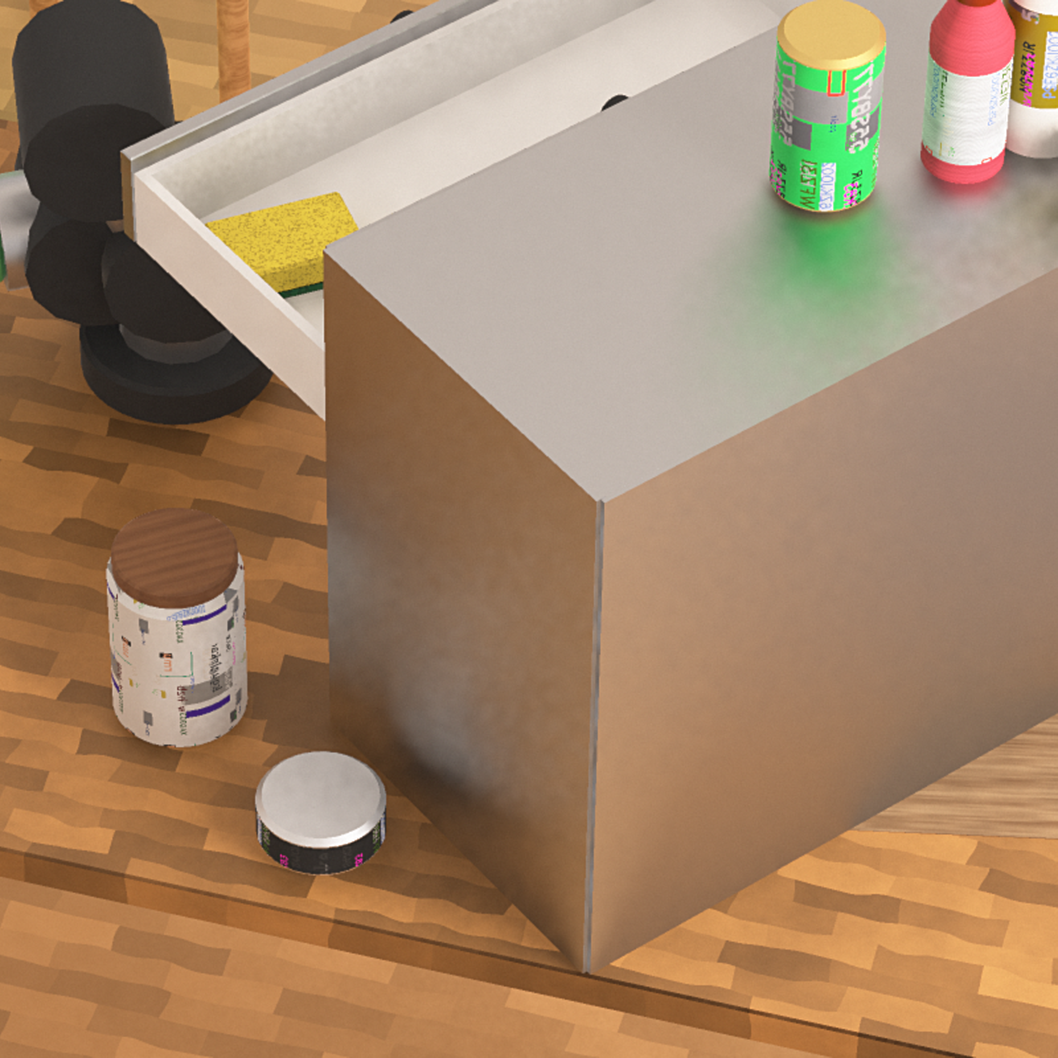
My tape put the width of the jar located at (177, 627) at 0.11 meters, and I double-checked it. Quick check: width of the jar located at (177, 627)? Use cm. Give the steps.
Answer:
Actual size = 11.0 cm, as given
There's nothing to calculate: the width is 11.0 cm.
